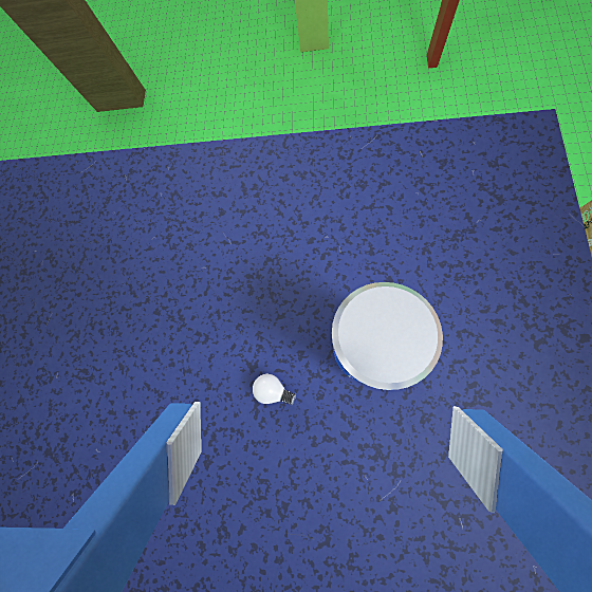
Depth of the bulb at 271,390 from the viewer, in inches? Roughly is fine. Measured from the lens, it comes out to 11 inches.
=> 11 inches
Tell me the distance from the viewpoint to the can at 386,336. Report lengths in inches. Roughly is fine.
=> 7 inches
